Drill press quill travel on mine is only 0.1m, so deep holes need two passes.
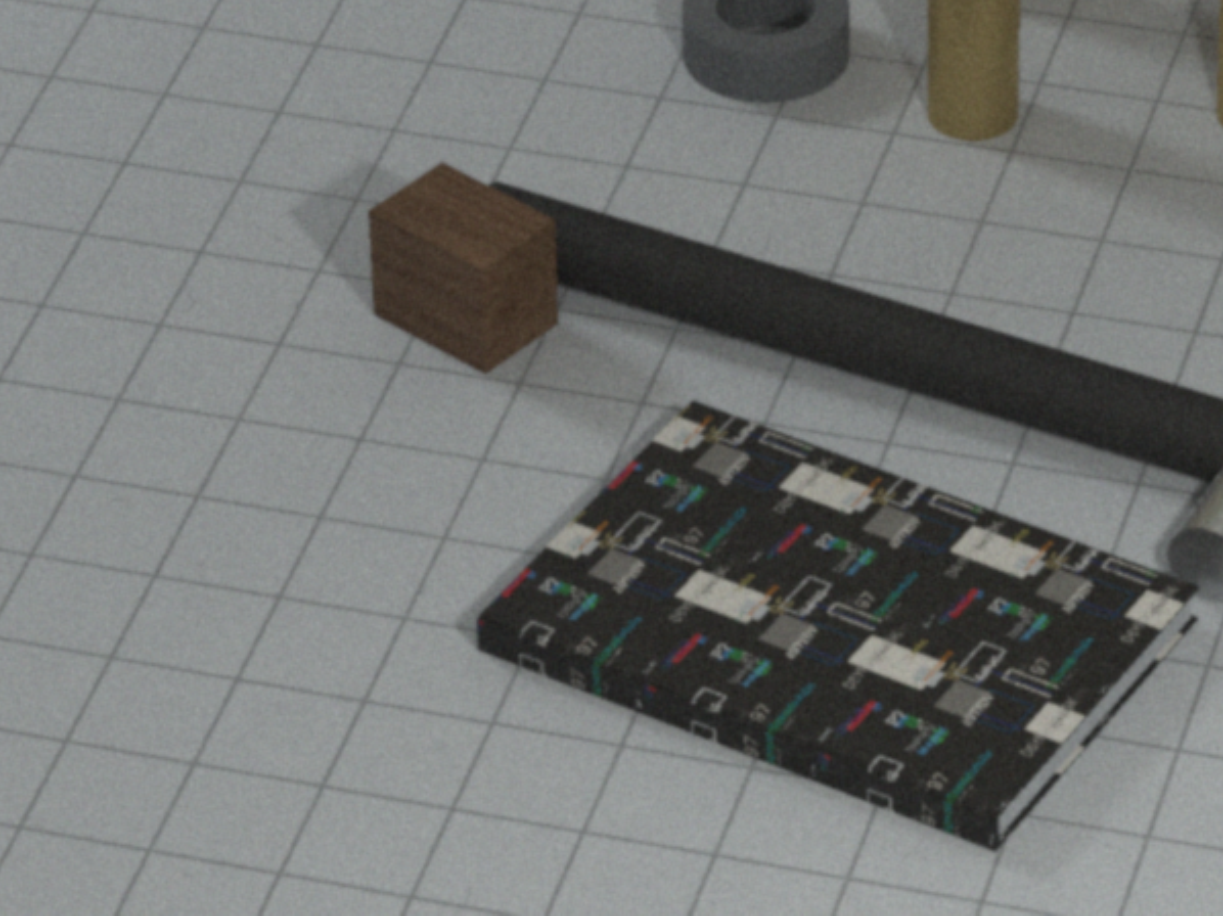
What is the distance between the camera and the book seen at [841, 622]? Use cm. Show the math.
True size ≈ 17.5 cm
Edge pixels: (575, 518), (1107, 723)
Apparent size = sqrt((1107 - 575)^2 + (723 - 518)^2) = 570 px
Focal length ≈ 7550 px
Depth = focal length * true size / apparent size = 7550 * 17.5 / 570 = 231.8 cm
